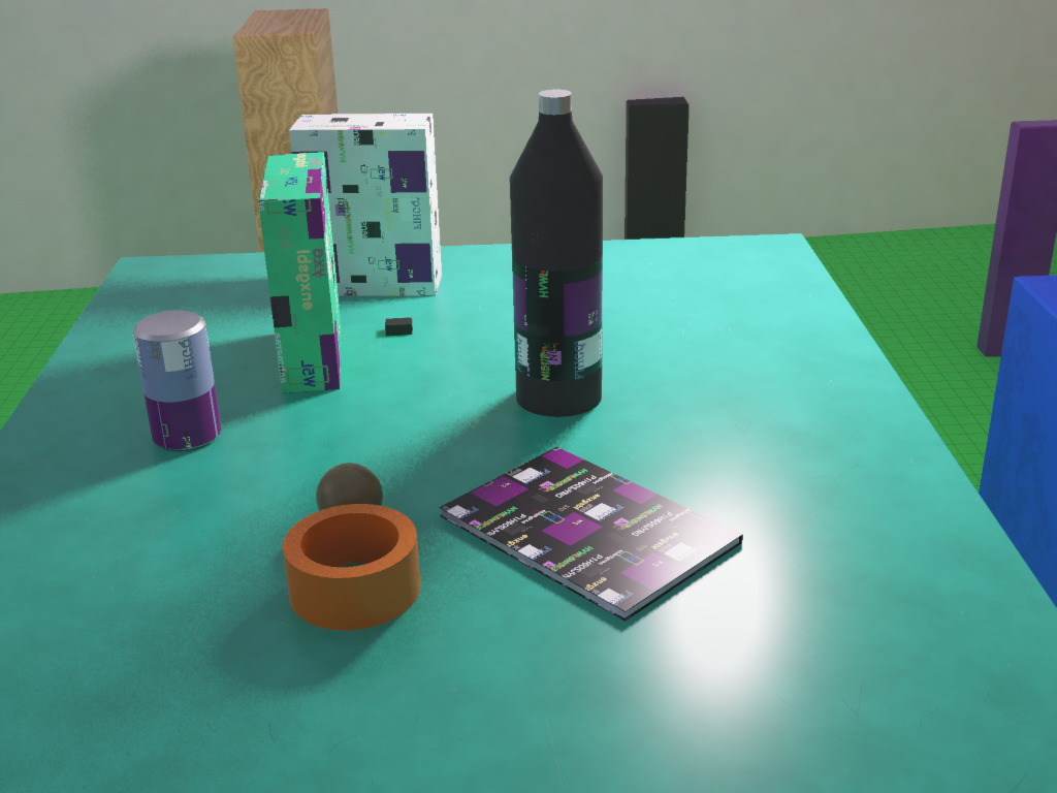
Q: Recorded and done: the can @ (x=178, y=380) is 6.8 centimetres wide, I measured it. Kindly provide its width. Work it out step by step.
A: Physical span = 6.8 cm (from the question)
No estimate is needed, so the answer is 6.8 cm.
